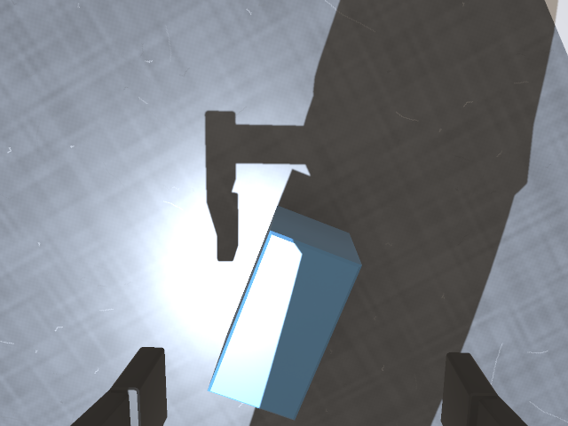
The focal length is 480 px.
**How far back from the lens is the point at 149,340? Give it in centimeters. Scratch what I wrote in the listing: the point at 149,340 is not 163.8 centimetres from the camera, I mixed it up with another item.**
24.9 centimetres

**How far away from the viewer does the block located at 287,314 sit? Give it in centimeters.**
18.6 centimetres

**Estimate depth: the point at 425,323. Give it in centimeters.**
24.2 centimetres

